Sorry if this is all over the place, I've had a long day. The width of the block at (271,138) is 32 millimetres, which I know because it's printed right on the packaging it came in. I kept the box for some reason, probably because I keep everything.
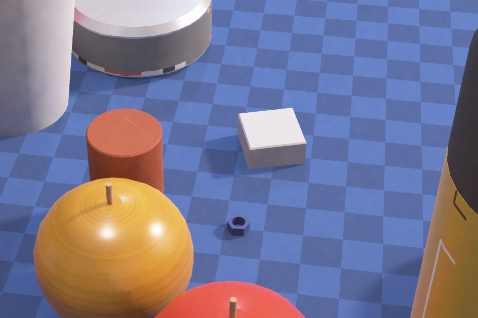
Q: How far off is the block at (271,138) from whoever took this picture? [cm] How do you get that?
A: True size = 3.2 cm, as given
Edges: (240, 142), (303, 134)
Size in pixels = √((303 − 240)² + (142 − 134)²) = 64 px
Focal length ≈ 1040 px
Depth = focal length × true size ÷ size in pixels = 1040 × 3.2 ÷ 64 = 52.0 cm
